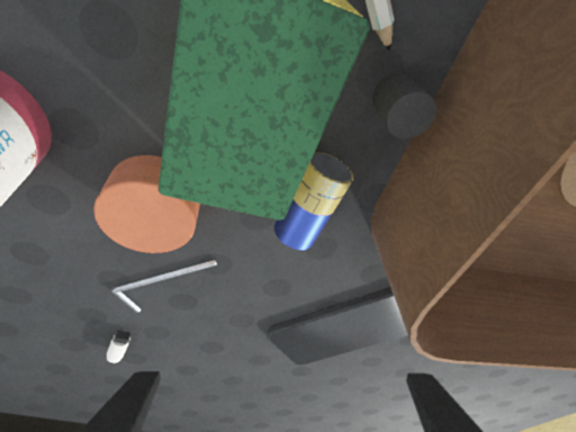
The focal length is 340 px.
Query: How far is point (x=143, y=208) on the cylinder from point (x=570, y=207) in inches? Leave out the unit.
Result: 10.2
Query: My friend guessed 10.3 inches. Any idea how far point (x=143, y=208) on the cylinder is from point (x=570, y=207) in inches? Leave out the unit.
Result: 10.2
